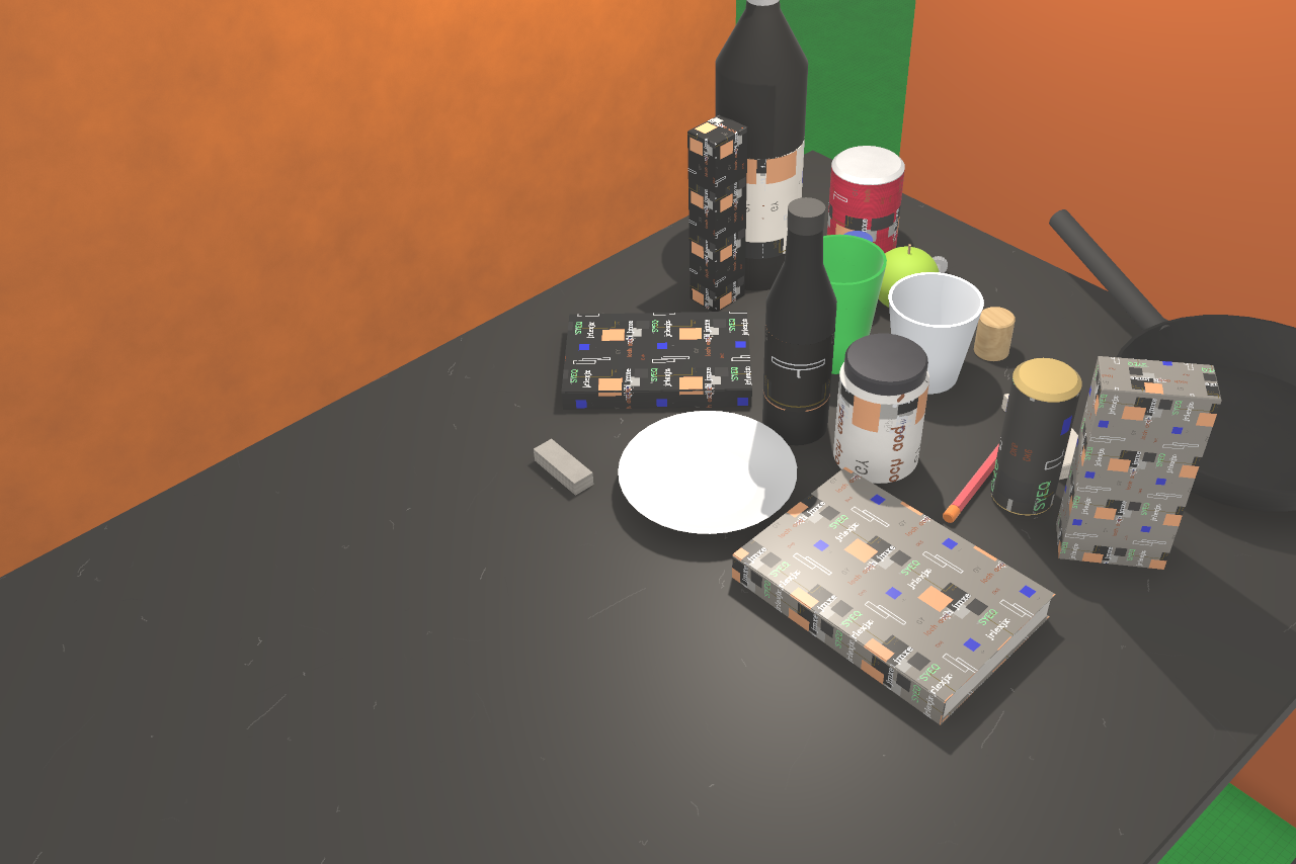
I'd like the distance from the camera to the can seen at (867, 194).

130.4 centimetres.

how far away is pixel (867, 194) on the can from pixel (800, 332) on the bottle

28.6 centimetres.

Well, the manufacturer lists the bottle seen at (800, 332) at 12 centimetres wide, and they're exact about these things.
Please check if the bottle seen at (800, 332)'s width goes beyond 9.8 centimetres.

Yes.

